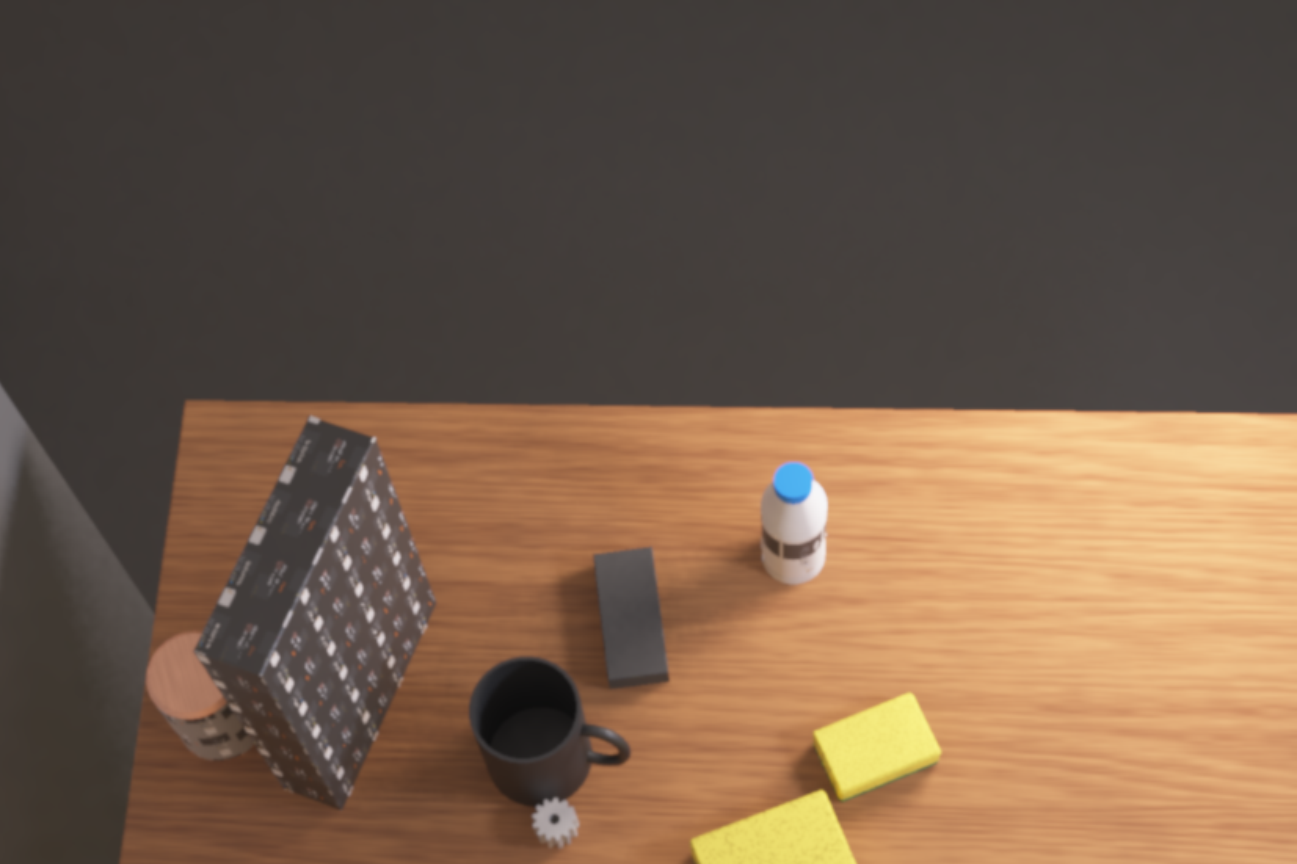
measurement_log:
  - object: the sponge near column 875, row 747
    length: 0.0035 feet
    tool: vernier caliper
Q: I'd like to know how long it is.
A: Roughly 0.3 feet. The 0.0035 feet figure must have the wrong number or unit.
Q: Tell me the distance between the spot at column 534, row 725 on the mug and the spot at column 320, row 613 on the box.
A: 0.9 feet
